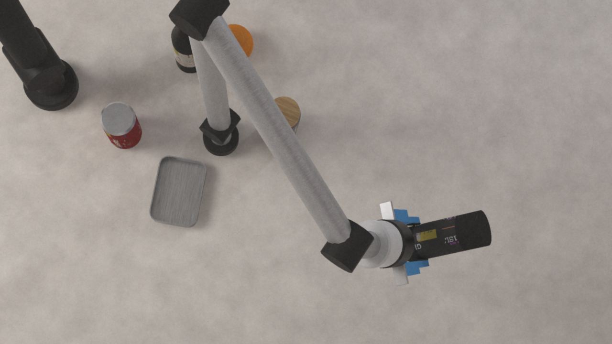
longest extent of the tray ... 0.14 metres.
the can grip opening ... 0.06 metres.
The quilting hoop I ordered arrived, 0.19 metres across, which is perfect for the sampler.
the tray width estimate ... 0.1 metres.
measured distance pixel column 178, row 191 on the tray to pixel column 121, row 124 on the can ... 0.19 metres.
